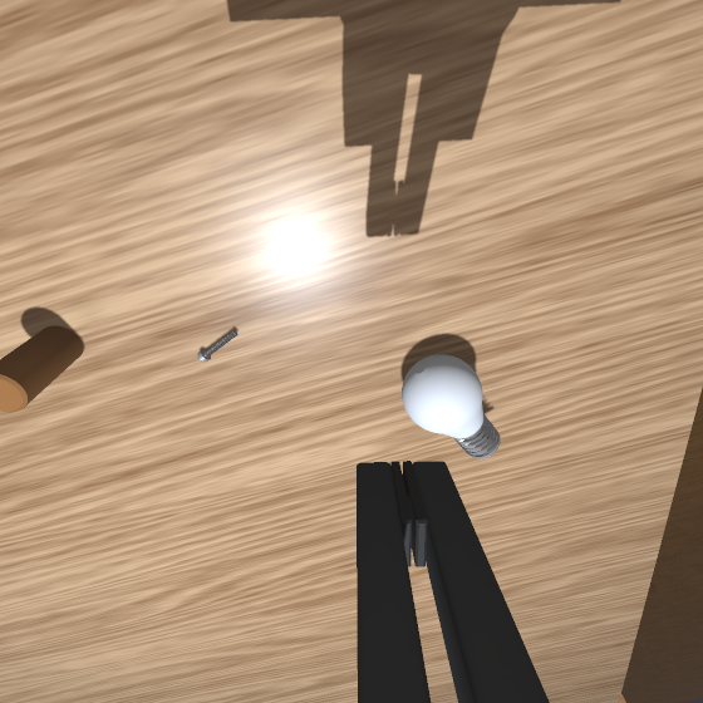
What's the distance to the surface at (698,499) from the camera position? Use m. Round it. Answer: 1.61 m
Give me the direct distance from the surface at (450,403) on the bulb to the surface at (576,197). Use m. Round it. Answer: 0.13 m
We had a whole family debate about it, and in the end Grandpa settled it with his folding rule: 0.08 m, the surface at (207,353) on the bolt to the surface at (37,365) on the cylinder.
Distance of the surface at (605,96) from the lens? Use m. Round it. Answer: 0.17 m
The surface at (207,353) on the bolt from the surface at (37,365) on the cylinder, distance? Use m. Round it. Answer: 0.08 m
